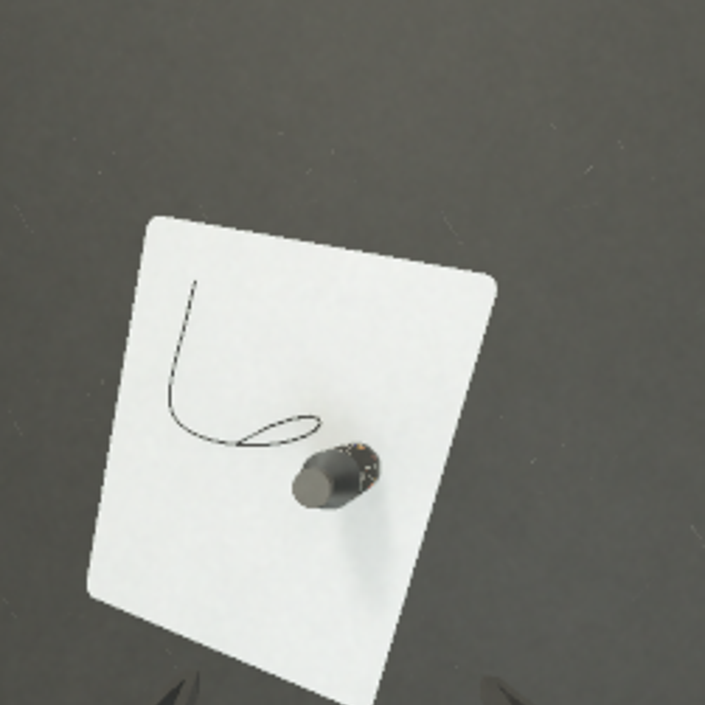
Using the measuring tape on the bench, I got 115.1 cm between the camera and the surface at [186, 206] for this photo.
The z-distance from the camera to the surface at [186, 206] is 115.1 cm.
